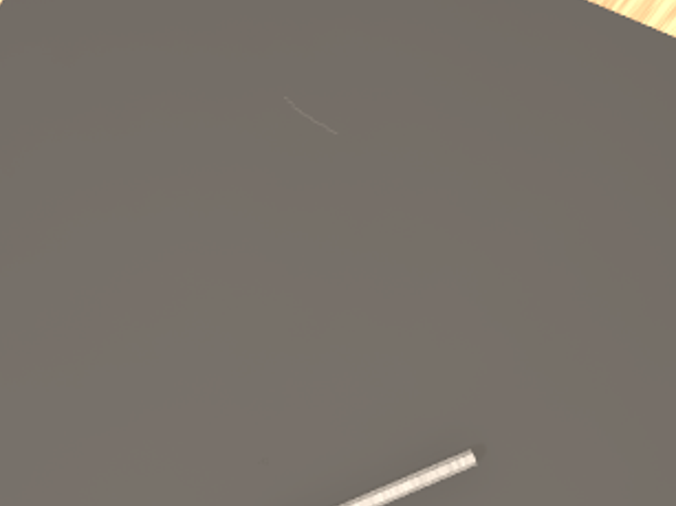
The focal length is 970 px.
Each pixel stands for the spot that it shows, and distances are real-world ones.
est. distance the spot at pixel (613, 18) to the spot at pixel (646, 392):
11.9cm.
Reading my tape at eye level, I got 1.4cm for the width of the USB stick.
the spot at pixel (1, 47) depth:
31.1cm.
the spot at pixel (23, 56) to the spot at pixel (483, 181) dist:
15.1cm.
